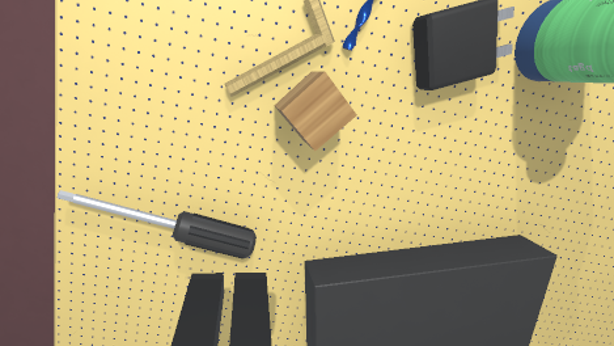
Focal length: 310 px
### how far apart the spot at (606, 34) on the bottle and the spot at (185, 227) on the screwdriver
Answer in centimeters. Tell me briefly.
26.4 cm or so.

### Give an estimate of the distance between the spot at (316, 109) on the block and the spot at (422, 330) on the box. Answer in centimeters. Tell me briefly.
approx 20.4 cm

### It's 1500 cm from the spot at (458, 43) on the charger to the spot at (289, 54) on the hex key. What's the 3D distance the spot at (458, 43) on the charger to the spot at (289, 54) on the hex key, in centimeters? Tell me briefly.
That 1500 cm doesn't fit this picture. I'd estimate 10.5 cm.

